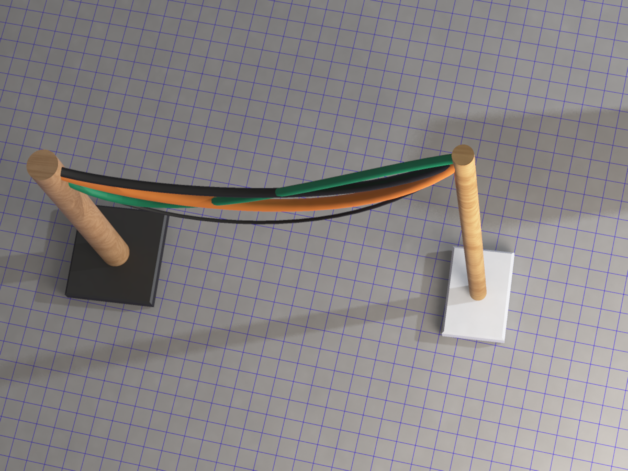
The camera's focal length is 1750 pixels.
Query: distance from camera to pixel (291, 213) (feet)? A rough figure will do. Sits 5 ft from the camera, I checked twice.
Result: 5 ft
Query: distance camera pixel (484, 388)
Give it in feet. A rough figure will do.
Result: ~5 ft
